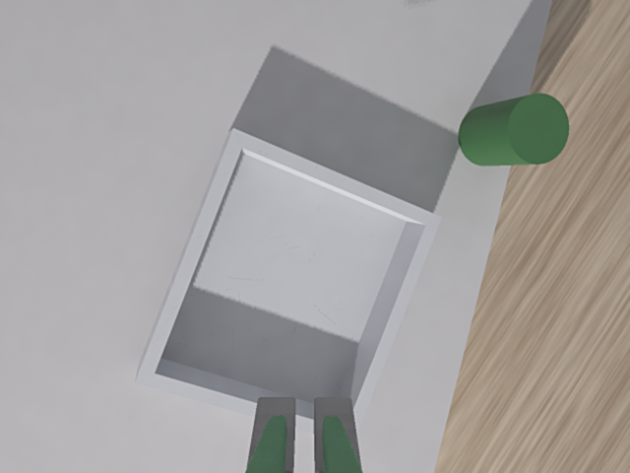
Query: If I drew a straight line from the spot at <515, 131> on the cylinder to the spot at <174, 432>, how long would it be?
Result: 188 mm.
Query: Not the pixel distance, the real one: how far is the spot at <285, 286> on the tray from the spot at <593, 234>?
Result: 160 mm.
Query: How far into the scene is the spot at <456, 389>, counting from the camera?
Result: 269 mm.
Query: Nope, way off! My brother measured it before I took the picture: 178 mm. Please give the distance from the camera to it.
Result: 178 mm.
